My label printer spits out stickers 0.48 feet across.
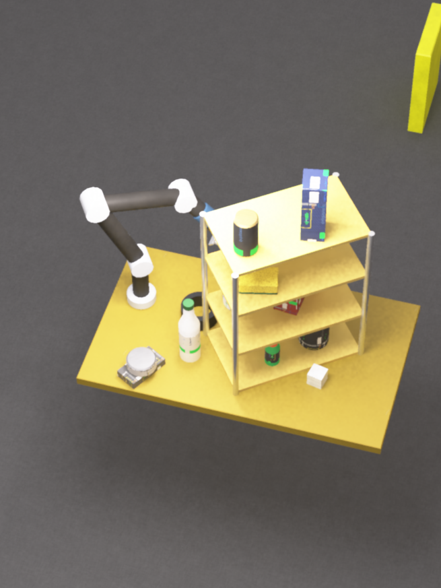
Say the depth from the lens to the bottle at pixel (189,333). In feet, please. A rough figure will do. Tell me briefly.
That's 15 feet.
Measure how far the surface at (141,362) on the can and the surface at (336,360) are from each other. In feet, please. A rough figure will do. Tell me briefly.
Straight line: 2 feet.
